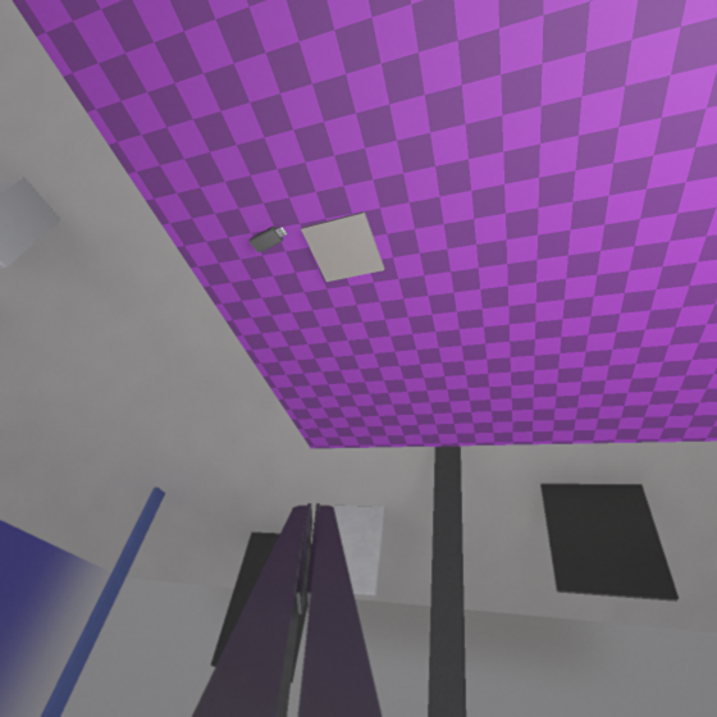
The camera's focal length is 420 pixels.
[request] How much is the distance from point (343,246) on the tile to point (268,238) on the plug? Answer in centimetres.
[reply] 6.4
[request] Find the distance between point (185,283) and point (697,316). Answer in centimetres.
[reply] 139.7
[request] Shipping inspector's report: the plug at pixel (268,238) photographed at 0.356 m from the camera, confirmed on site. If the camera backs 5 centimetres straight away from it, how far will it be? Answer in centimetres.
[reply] 40.6
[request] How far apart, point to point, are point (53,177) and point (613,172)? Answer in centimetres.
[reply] 143.5
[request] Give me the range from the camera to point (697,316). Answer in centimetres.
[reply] 36
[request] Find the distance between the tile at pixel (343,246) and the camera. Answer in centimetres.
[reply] 35.5
